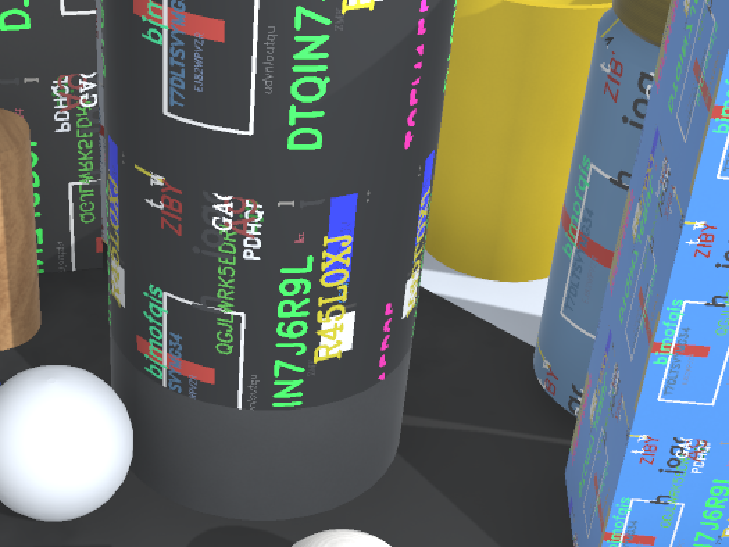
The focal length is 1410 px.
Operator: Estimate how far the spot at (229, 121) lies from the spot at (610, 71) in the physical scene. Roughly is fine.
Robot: 12 cm
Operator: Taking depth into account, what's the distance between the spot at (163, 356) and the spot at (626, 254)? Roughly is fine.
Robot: 12 cm
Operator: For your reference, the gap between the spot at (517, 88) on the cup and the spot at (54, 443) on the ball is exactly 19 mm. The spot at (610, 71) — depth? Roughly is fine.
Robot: 39 cm
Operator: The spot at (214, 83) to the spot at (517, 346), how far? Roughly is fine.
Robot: 19 cm
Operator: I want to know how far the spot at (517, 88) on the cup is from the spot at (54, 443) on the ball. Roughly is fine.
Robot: I think there's been a mix-up: it looks like 19 cm, not 19 mm.
